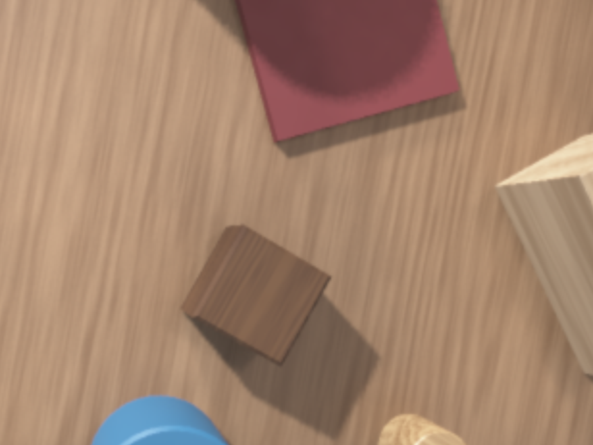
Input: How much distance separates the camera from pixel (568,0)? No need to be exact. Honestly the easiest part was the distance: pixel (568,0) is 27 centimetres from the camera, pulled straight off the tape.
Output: 27 centimetres
